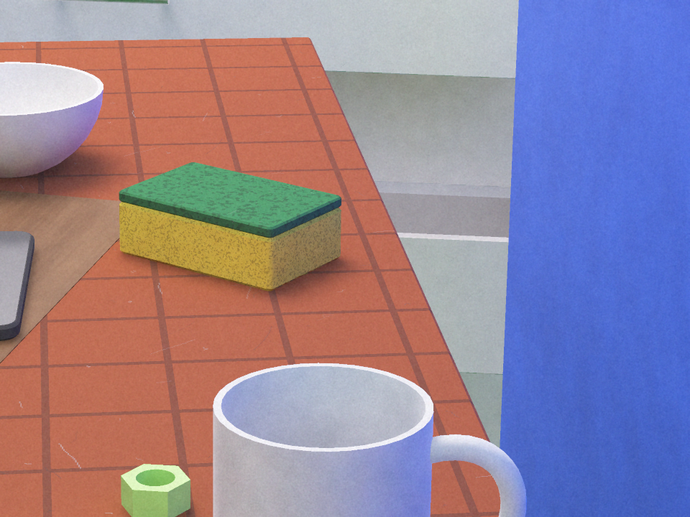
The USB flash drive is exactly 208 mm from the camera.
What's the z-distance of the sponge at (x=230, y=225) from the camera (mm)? roughly 1239 mm
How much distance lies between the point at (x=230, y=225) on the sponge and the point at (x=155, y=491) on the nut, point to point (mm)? roughly 285 mm
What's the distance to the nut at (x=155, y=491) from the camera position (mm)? roughly 978 mm
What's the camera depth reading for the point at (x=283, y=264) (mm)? roughly 1240 mm
